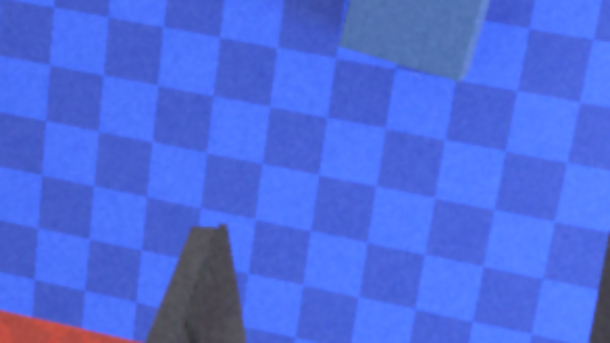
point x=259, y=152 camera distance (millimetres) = 267
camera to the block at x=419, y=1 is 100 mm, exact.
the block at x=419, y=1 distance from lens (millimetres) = 100
